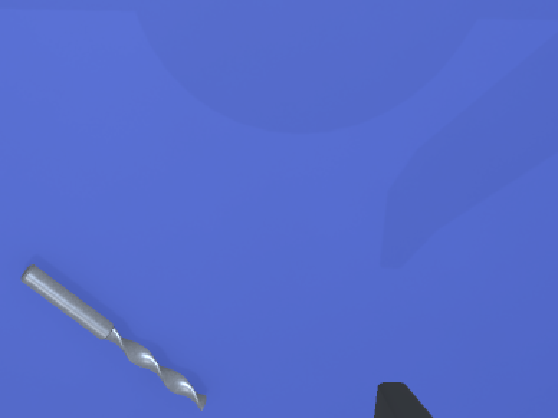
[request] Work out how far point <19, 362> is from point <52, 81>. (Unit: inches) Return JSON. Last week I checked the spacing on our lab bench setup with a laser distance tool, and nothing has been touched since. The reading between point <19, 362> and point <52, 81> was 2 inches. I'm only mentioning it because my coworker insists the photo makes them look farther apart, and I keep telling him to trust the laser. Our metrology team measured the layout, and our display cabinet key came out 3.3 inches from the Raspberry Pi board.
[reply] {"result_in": 2}
